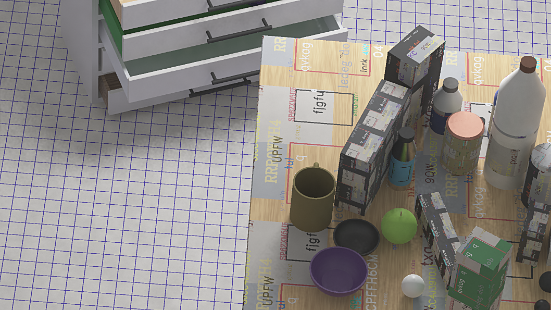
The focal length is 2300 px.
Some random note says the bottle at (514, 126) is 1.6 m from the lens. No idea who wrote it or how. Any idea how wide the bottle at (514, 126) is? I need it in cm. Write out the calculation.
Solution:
Depth ≈ 429.4 cm
Opposite edges: (493, 118), (538, 127)
Span in pixels = √((538 - 493)² + (127 - 118)²) = 46 px
True span = depth × span in pixels / focal length = 429.4 × 46 / 2300 = 8.6 cm
